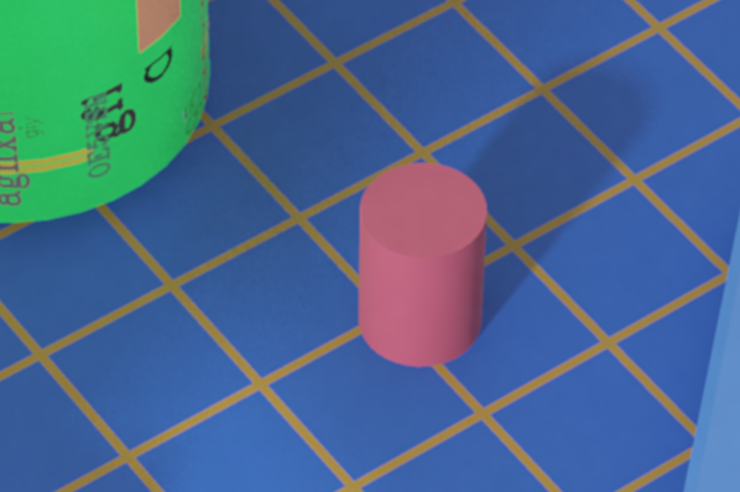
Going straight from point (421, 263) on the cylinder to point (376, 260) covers 0.8 cm.
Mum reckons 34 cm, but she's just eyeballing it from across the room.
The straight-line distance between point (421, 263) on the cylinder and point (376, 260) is 0.8 cm.
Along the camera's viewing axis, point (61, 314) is 66.3 cm out.
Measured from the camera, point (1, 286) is 66.7 cm away.
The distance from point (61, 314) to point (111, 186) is 2.3 cm.
